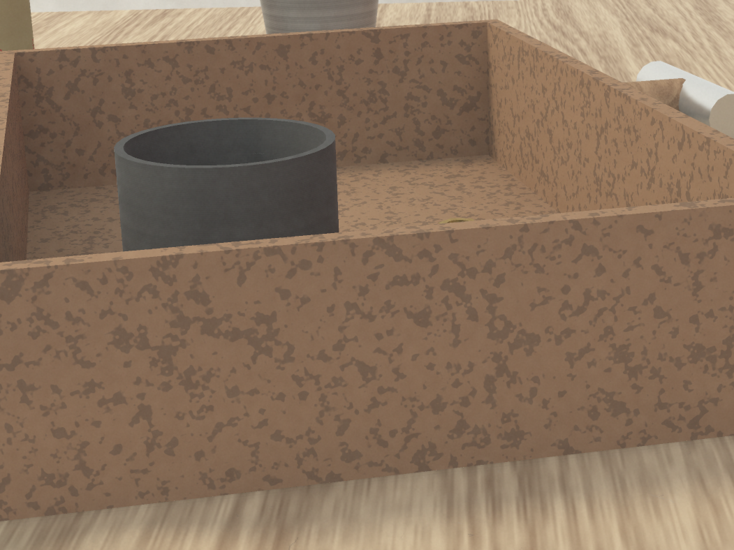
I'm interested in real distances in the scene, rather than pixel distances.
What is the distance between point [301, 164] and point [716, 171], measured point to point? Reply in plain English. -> Somewhere around 15.2 centimetres.
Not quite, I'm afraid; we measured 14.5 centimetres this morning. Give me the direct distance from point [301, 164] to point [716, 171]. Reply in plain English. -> The stated value is 14.5 centimetres.
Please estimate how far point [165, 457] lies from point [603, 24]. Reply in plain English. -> I get 85.8 centimetres.
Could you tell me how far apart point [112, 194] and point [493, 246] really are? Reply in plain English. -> 35.5 centimetres
